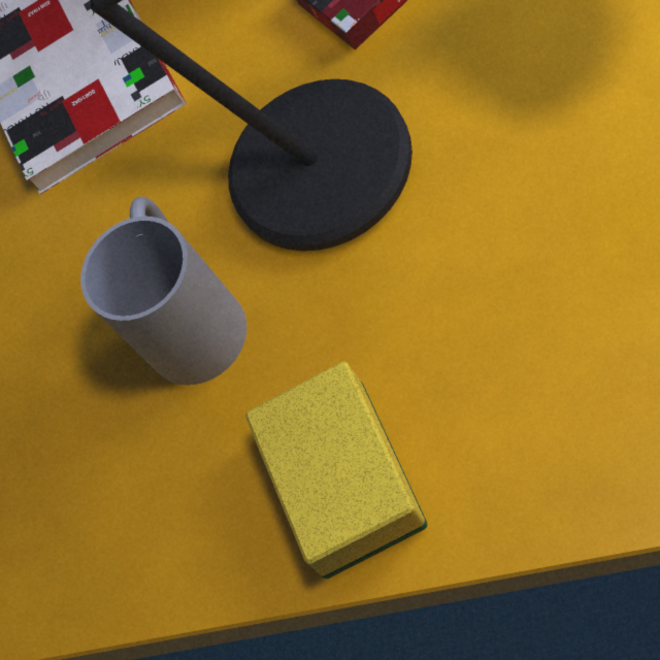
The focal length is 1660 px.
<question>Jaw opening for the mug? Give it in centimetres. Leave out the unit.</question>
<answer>6.9</answer>
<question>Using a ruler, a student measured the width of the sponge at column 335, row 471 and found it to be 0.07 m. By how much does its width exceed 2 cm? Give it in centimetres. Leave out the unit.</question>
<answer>5</answer>
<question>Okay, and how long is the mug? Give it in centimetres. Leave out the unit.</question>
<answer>11.4</answer>
